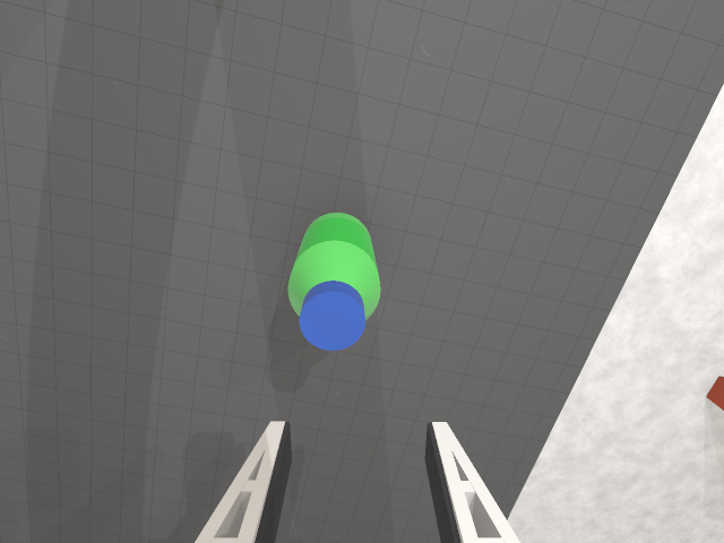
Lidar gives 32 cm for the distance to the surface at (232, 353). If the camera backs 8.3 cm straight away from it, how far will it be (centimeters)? 40.3
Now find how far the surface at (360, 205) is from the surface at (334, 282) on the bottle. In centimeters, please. 10.6
